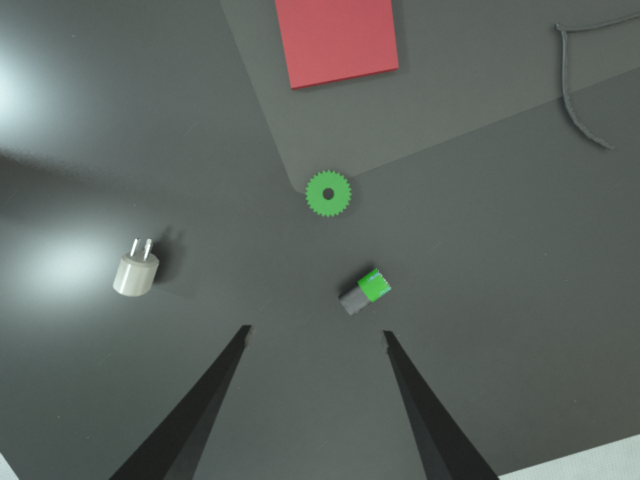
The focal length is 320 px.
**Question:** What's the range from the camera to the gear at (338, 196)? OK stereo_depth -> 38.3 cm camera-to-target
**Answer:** 38.3 cm

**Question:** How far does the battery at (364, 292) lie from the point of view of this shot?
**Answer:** 38.9 cm

